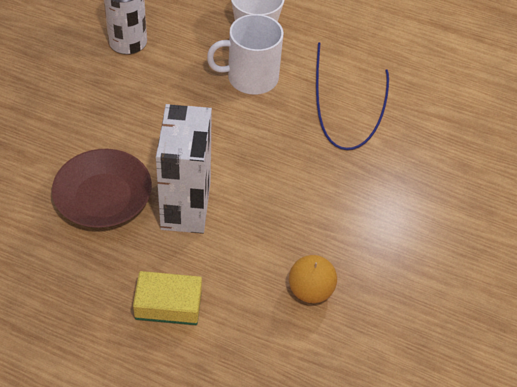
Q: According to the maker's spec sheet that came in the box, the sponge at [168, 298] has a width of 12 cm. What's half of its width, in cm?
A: That comes to 6 cm.
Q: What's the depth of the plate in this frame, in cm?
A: The camera is 174.7 cm from the plate.
